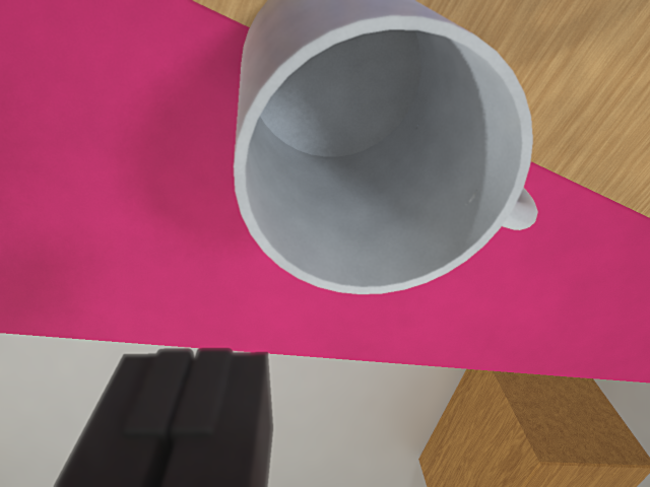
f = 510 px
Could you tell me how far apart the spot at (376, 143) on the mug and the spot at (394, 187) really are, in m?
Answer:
About 0.045 metres.
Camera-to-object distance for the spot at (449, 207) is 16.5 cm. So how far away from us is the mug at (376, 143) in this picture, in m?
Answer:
About 0.228 metres.
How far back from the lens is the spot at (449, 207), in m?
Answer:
0.165 metres.
